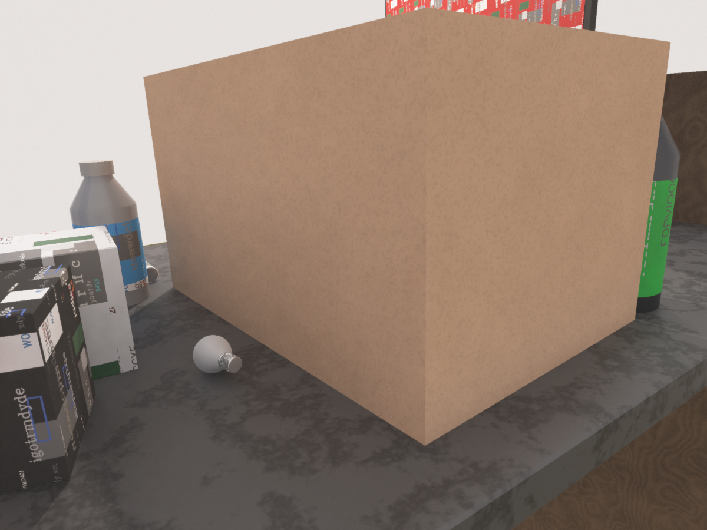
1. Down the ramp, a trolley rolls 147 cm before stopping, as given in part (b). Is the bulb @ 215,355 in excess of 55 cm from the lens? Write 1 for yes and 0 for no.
0
